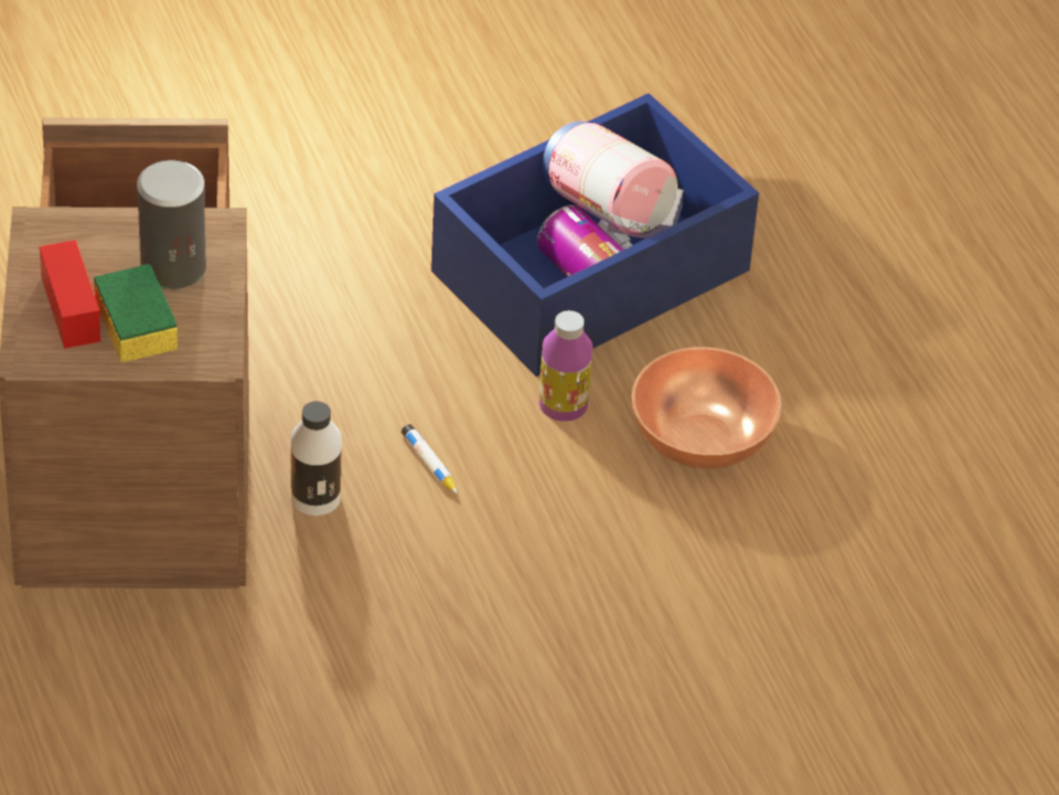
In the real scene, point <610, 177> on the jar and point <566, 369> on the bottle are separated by 0.23m, point to point.
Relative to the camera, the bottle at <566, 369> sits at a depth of 4.01m.
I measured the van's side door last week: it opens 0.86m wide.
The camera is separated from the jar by 4.09m.
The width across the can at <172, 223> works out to 0.06m.
